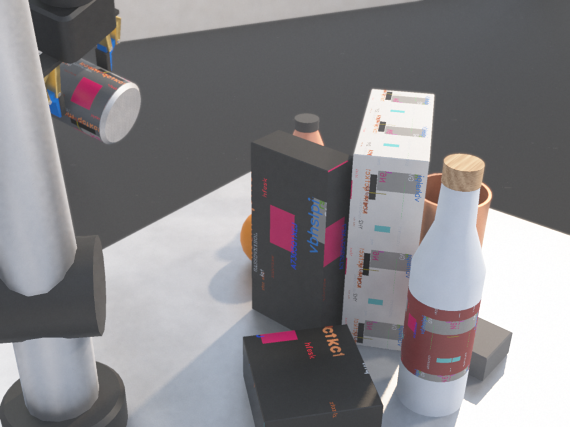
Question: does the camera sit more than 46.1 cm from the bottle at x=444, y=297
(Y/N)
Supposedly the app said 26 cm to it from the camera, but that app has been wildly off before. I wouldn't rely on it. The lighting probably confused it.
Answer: Y

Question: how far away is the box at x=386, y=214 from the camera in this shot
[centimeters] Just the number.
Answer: 65.3

